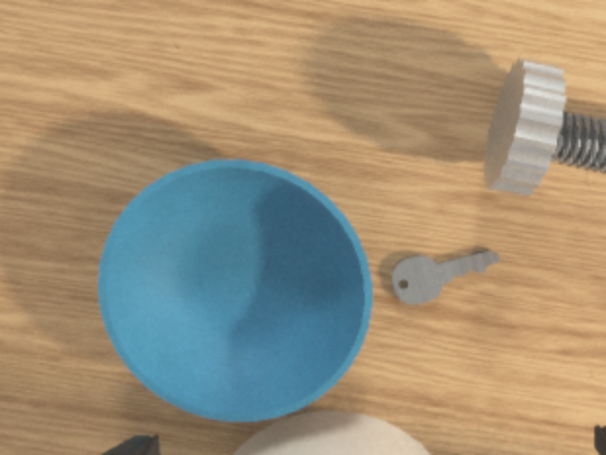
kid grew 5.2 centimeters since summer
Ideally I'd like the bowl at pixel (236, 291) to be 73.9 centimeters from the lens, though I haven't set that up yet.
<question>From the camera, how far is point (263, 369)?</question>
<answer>Point (263, 369) sits about 27.7 centimeters away.</answer>
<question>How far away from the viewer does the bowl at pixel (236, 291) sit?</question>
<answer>28.1 centimeters.</answer>
